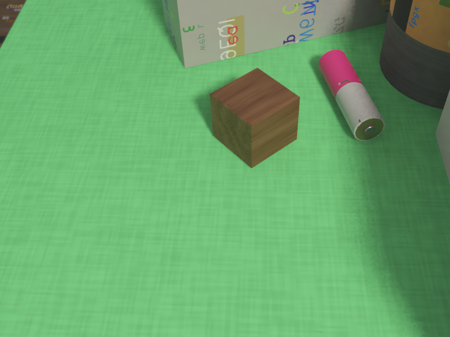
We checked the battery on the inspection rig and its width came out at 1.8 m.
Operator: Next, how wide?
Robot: About 1.8cm, going by the photo. Is 1.8 m a typo?
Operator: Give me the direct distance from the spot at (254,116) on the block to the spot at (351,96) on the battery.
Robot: approx. 6.8cm
